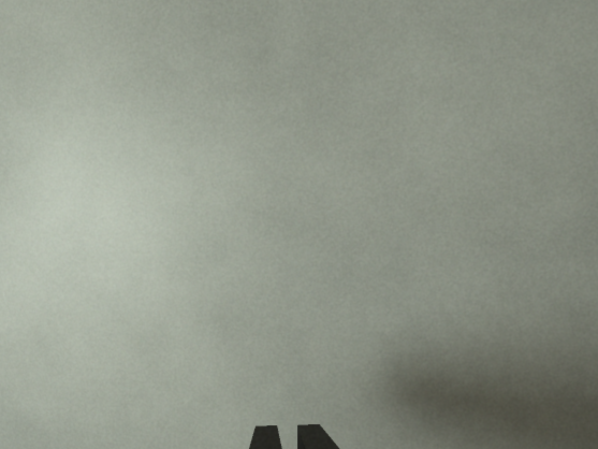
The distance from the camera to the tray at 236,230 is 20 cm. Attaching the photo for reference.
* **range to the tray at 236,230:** 20 cm
